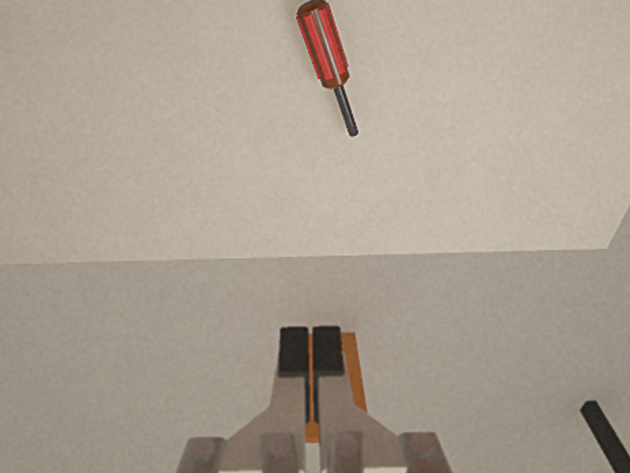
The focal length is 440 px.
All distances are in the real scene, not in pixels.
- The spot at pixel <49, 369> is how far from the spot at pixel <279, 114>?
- Around 85.5 inches, point to point.
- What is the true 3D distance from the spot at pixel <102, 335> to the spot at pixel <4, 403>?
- Approximately 30.8 inches.
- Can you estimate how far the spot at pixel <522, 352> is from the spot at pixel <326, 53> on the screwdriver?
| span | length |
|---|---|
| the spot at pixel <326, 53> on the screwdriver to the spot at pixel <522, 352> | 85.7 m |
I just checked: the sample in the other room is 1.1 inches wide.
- I think there's been a mix-up: it looks like 85.7 inches, not 85.7 m.
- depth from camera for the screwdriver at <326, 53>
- I'd estimate 13.1 inches.
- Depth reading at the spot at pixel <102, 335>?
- Maybe 75.7 inches.
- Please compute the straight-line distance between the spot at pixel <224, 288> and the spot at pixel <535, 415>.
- That's roughly 76 inches.
